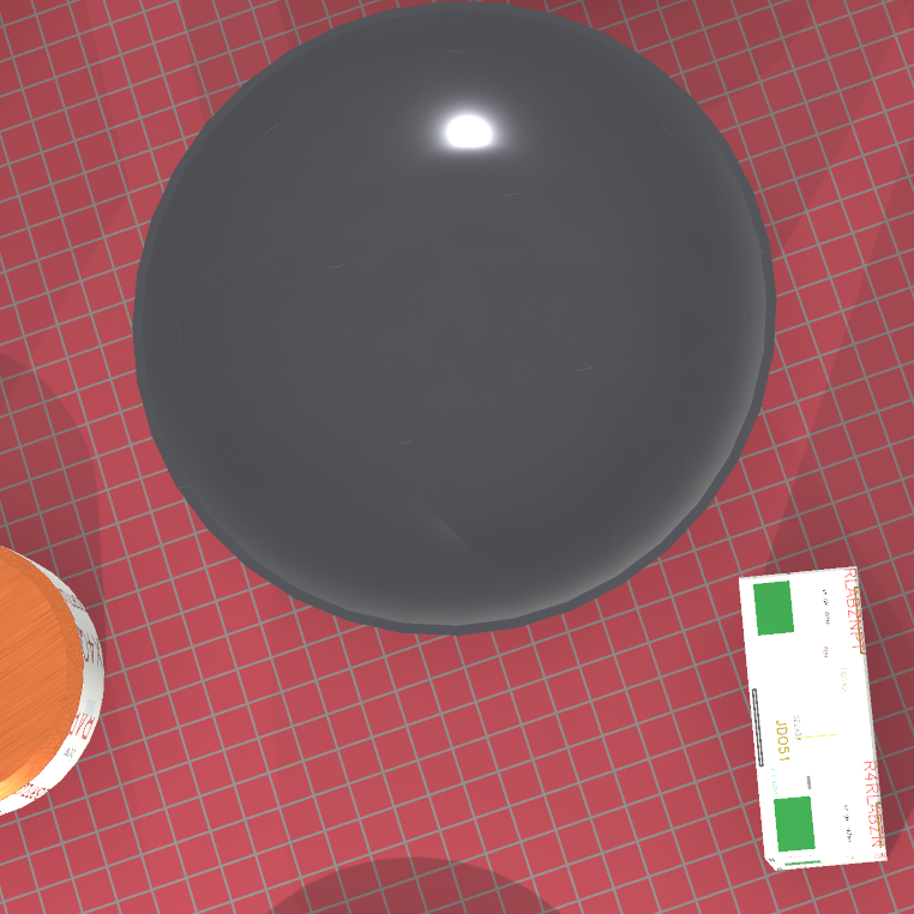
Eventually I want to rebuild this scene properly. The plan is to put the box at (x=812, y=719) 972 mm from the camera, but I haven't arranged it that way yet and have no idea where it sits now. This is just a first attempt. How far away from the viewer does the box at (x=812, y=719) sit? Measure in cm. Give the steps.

Actual size ≈ 8.4 cm
Opposite edges: (798, 573), (826, 865)
Apparent size = √((826 − 798)² + (865 − 573)²) = 293 px
Focal length ≈ 3240 px
Depth = focal length × actual size / apparent size = 3240 × 8.4 / 293 = 92.9 cm
